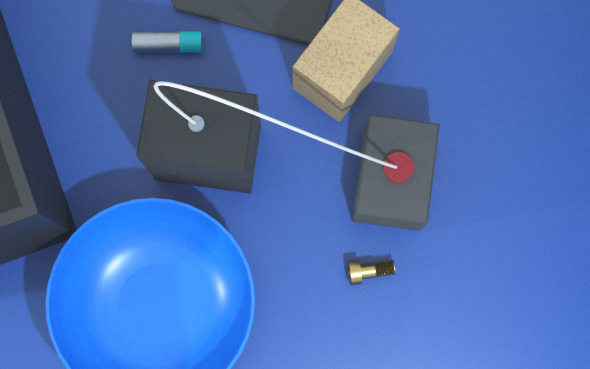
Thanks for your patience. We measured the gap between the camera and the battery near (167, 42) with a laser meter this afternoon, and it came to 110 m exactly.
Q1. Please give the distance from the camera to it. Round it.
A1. Roughly 106 centimeters. The 110 m figure must have the wrong number or unit.

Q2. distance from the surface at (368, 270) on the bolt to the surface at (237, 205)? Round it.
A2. 15 centimeters

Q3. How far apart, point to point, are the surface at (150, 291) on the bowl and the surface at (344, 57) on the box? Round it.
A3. 30 centimeters

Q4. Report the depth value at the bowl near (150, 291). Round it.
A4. 103 centimeters

